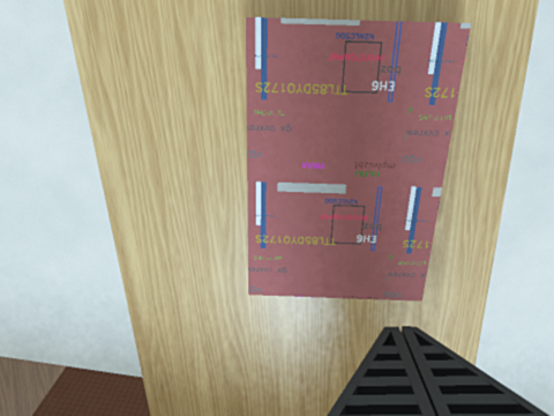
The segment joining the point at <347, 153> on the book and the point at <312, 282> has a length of 9.8 centimeters.
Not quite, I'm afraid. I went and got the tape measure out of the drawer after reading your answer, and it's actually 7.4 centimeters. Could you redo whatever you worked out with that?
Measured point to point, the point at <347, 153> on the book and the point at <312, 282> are 7.4 centimeters apart.
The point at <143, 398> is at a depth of 53.2 centimeters.
